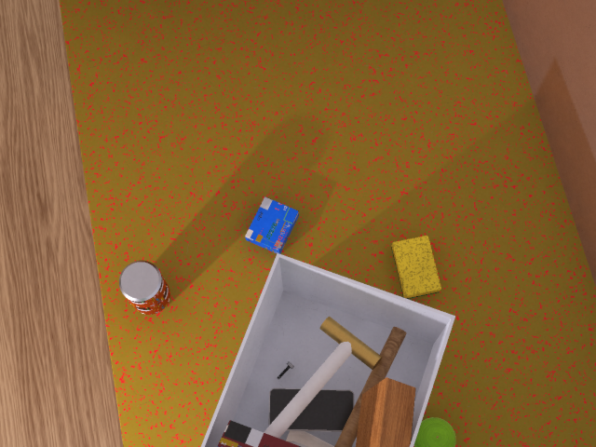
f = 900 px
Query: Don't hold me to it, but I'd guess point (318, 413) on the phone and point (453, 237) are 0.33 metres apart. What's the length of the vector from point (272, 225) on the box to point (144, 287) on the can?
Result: 0.27 metres
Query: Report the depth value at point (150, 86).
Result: 1.79 metres
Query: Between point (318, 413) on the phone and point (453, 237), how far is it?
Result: 0.42 metres
